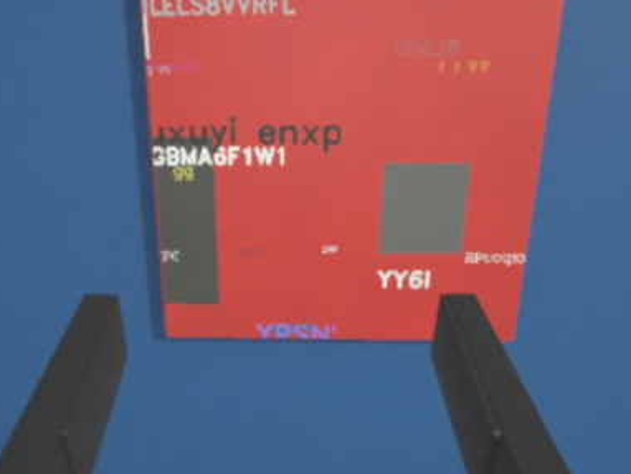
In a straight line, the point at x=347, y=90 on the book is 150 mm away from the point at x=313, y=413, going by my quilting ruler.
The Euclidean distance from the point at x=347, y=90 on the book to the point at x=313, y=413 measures 150 mm.
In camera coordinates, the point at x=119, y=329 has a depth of 118 mm.
